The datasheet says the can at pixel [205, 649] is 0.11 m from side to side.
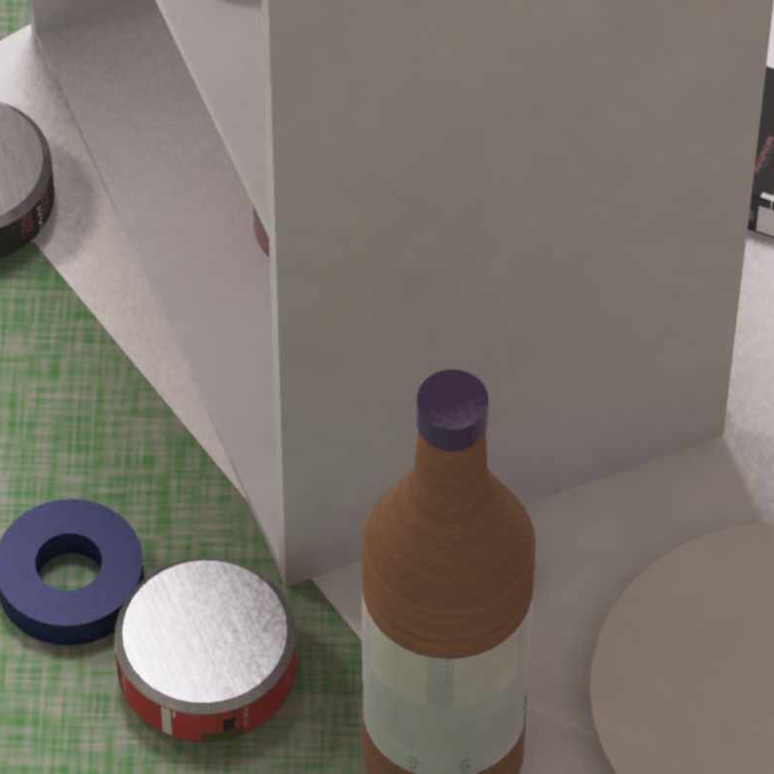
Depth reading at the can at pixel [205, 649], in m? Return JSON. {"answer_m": 2.87}
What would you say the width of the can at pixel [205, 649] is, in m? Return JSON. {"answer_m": 0.11}
